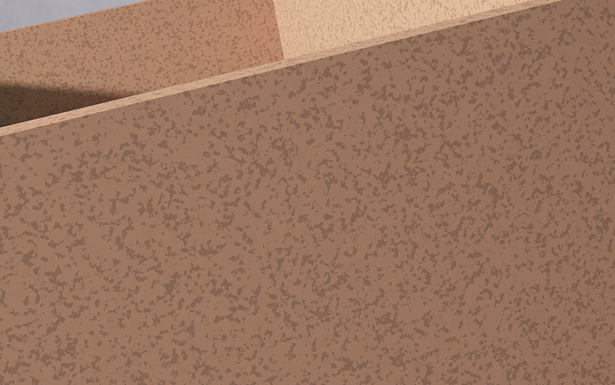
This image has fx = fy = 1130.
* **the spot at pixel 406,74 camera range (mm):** 258
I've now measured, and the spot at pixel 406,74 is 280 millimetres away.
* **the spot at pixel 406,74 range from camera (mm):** 280
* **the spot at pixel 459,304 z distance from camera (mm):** 297
